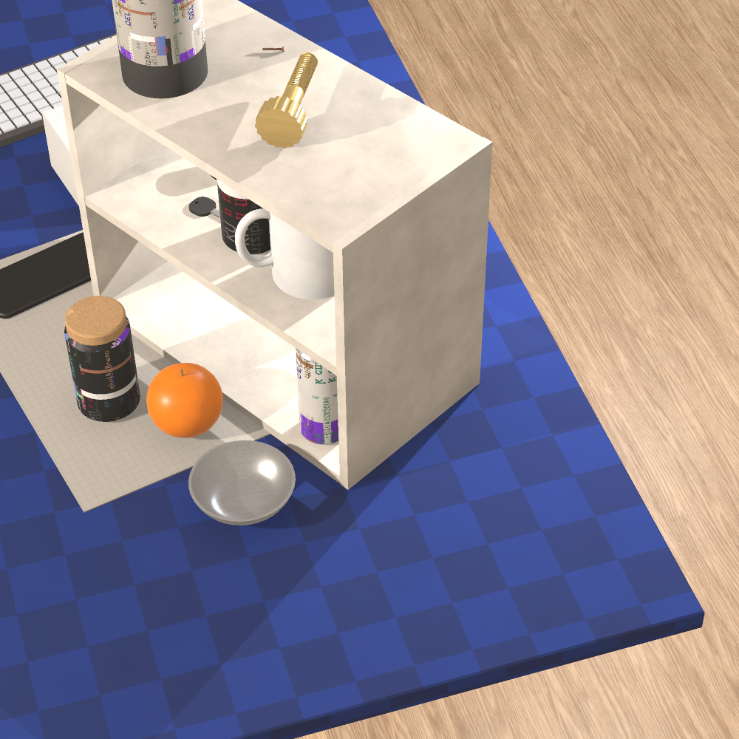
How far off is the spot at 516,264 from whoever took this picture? 3.13m.
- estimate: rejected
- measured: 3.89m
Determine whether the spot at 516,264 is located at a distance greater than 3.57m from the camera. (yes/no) Yes
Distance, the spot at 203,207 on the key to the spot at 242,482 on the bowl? I get 0.37m.
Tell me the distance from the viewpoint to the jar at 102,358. 2.34m from the camera.
